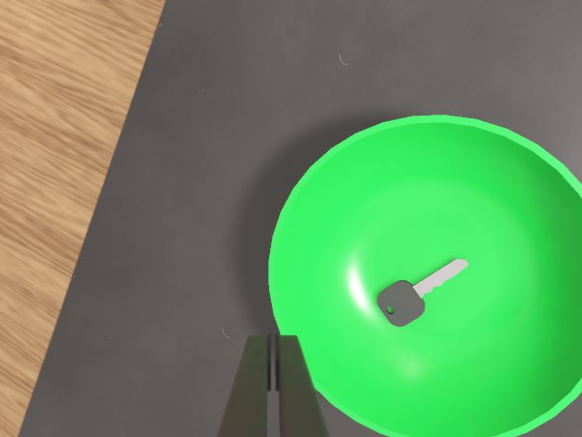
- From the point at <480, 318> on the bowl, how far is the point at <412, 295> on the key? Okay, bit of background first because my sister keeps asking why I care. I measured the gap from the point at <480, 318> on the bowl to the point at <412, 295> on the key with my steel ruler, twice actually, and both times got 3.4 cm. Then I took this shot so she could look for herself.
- 3.4 cm
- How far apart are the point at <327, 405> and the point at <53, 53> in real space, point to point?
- 130.4 cm
